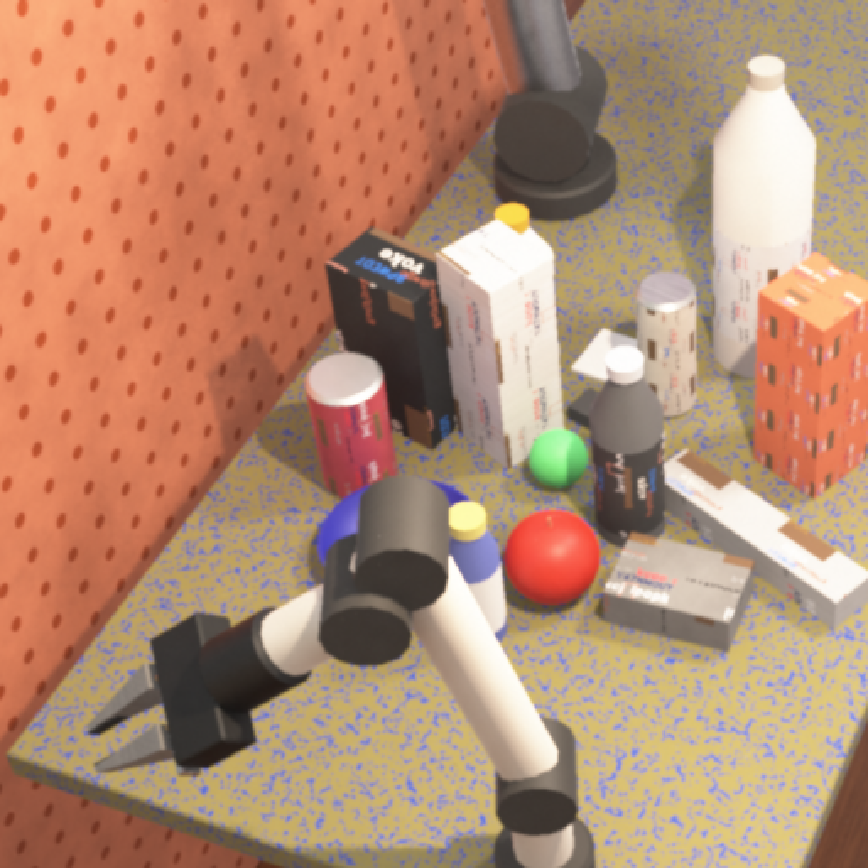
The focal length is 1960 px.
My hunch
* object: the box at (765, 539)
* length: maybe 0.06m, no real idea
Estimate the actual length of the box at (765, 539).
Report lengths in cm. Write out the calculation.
Depth ≈ 164.8 cm
Edge pixels: (666, 472), (860, 607)
Size in the image = √((860 - 666)² + (607 - 472)²) = 236 px
Real size = depth · size in the image / focal length = 164.8 · 236 / 1960 = 19.8 cm
